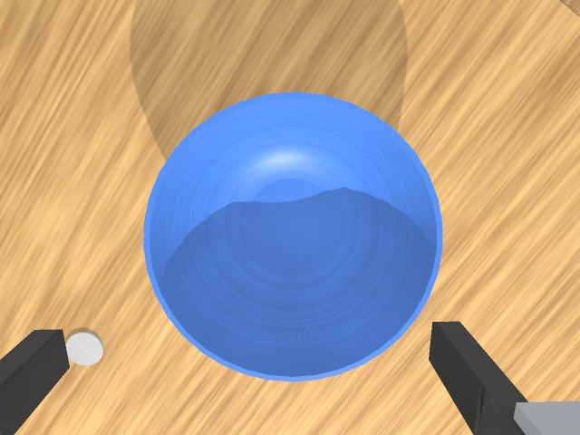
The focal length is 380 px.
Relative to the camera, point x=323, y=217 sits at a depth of 0.24 m.
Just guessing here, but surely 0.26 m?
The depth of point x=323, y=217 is 0.24 m.
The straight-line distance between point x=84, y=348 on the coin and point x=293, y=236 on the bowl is 0.16 m.
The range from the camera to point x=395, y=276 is 0.22 m.
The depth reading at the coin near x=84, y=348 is 0.26 m.
